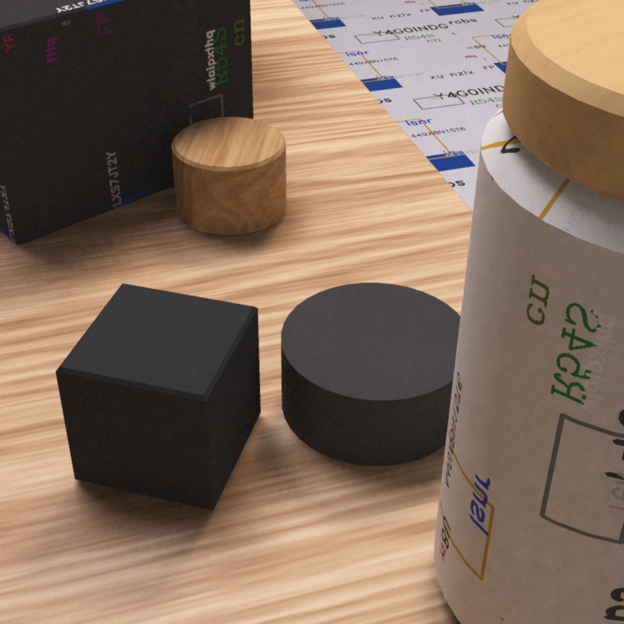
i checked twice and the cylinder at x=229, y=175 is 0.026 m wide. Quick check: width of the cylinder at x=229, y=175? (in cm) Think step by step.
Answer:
Real size = 2.6 cm (from the question)
There's nothing to calculate: the width is 2.6 cm.
